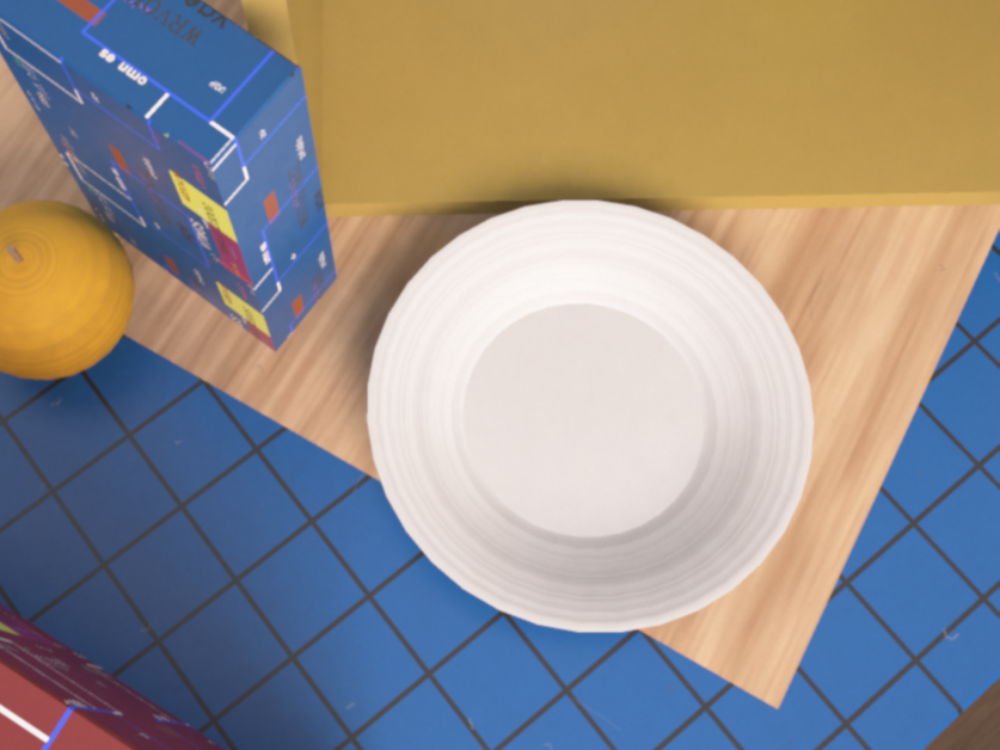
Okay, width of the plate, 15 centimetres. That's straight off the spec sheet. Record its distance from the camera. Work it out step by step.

Real span ≈ 15.0 cm (as stated)
Opposite edges: (368, 416), (811, 416)
Span in the image = 811 - 368 = 443 px
Focal length ≈ 1300 px
Depth = focal length × real span / span in the image = 1300 × 15.0 / 443 = 44.0 cm
